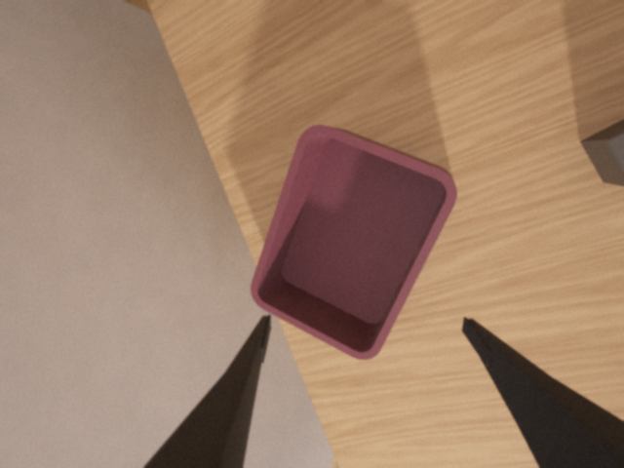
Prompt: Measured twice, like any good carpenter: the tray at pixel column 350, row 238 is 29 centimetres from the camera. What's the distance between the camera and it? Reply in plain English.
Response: It's 29 centimetres away.

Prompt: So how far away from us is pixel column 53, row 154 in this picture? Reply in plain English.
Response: Depth: 44.9 centimetres.

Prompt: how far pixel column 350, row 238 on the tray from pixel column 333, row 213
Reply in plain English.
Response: I get 2.5 centimetres.

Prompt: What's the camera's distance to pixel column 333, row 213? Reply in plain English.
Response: That's 29 centimetres.

